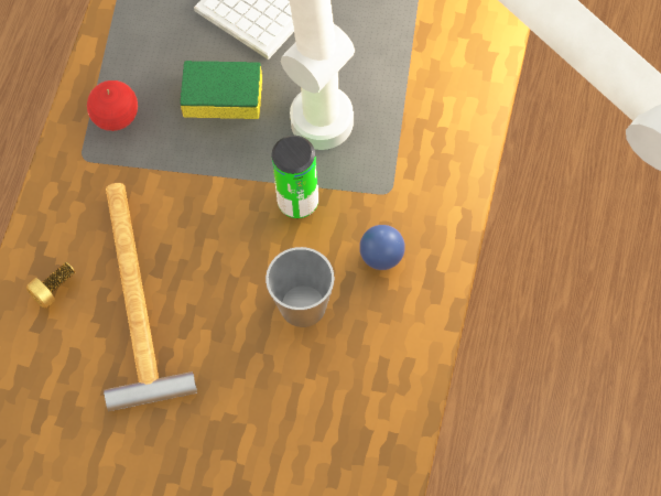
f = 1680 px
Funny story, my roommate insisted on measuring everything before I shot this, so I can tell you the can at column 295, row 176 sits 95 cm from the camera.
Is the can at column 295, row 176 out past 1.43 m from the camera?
No
